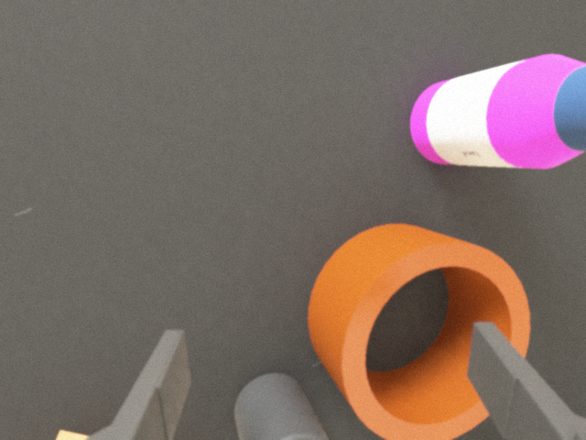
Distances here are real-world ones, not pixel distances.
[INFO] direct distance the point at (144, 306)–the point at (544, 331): 0.245m
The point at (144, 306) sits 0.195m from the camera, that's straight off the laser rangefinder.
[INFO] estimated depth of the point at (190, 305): 0.201m
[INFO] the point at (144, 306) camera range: 0.195m
